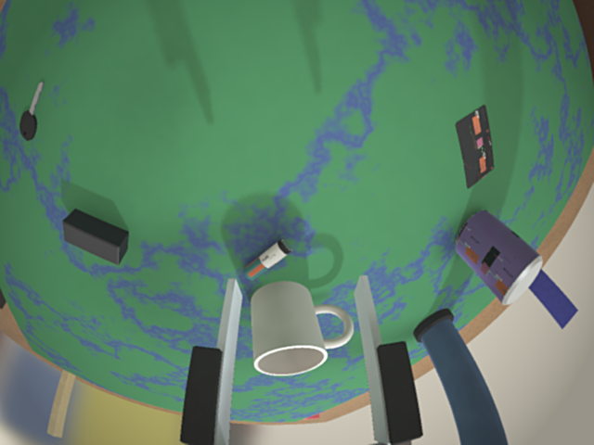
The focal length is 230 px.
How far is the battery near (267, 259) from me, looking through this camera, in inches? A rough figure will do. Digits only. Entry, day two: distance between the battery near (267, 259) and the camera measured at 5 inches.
5
